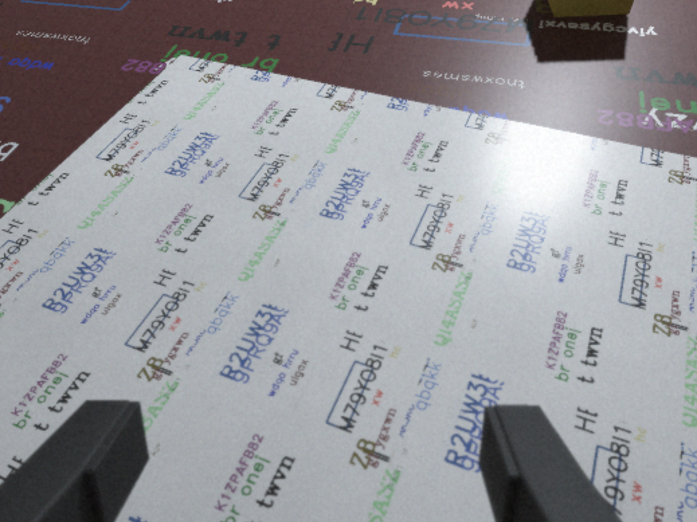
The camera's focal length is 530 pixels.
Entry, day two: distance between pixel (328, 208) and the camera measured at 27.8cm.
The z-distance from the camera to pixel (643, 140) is 29.5cm.
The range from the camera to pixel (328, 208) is 27.8cm.
